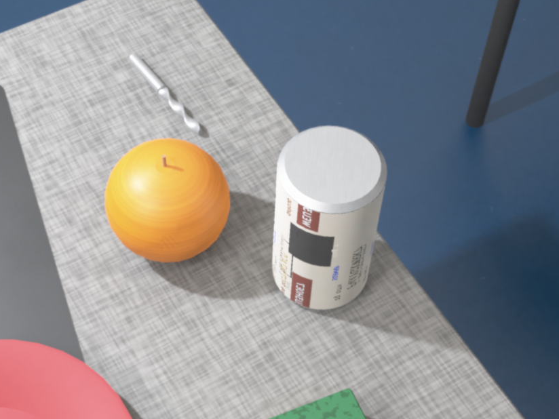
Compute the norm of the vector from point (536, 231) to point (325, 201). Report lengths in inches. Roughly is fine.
~37 in.
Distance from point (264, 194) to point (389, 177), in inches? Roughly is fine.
~31 in.
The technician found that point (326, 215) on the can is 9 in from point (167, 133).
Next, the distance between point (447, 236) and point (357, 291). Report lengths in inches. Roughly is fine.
~33 in.
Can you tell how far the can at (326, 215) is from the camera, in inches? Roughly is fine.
~26 in.
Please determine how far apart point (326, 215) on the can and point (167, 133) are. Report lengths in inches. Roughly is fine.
9 in.
